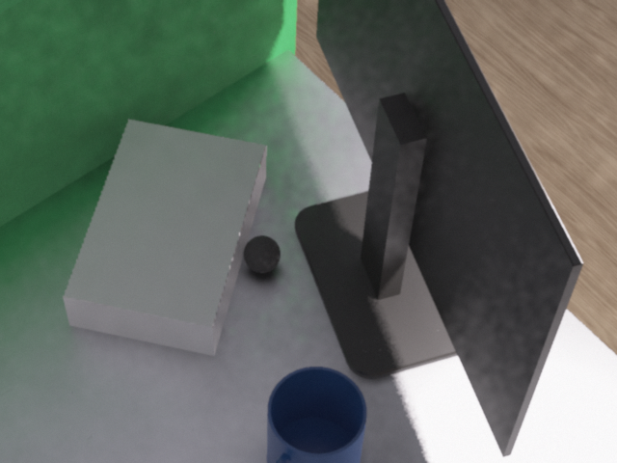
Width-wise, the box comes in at 0.16 m.
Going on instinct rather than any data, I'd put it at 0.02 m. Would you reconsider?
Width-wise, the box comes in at 0.16 m.
